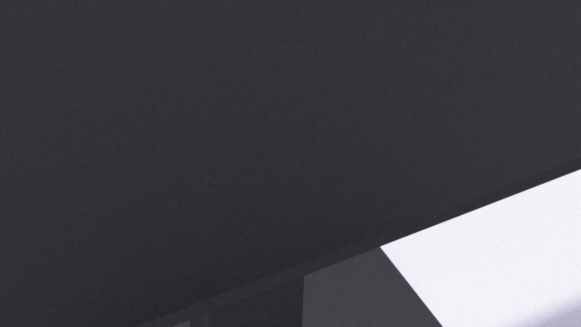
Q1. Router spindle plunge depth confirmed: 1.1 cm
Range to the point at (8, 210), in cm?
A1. 48.9 cm.

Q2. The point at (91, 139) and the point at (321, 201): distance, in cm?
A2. 13.7 cm.

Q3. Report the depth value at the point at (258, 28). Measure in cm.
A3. 49.2 cm.

